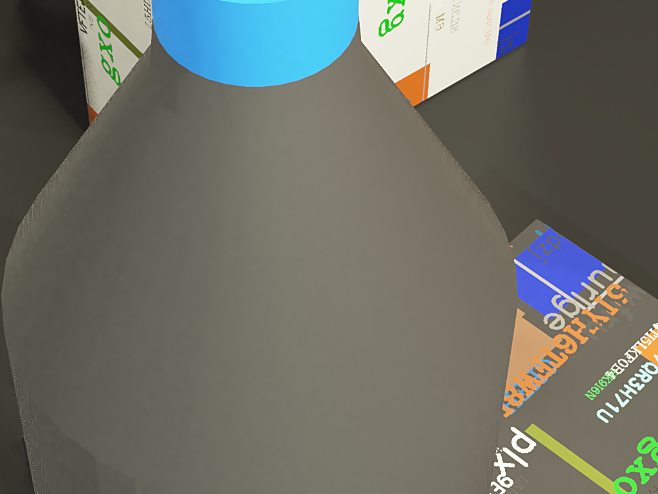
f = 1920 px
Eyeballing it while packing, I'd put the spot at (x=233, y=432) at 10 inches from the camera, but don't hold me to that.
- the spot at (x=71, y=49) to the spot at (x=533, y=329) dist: 8.4 inches
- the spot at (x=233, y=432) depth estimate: 11.7 inches
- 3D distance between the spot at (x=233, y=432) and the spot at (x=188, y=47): 2.5 inches
